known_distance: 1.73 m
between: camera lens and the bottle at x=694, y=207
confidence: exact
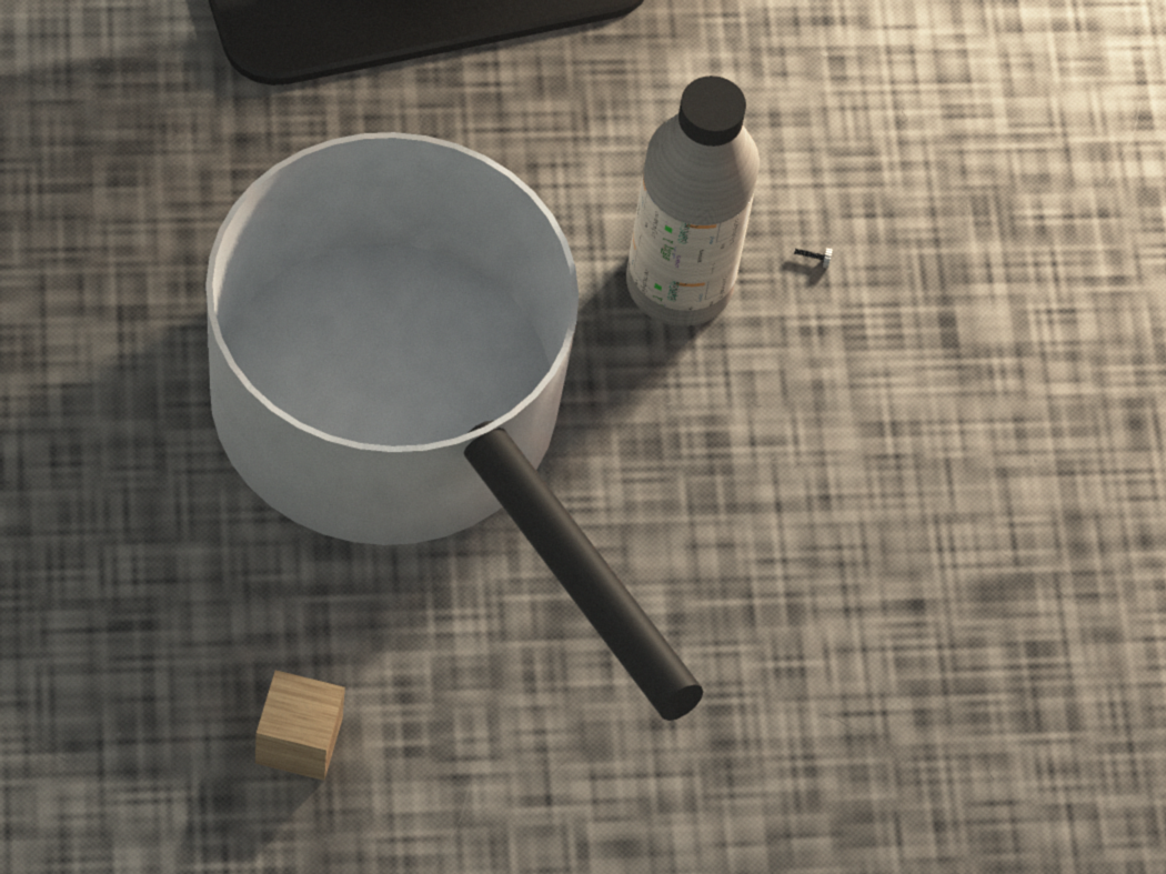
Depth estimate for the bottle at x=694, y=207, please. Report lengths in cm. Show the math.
Depth: about 173.0 cm (your figure)
There's nothing to calculate: the depth is 173.0 cm.
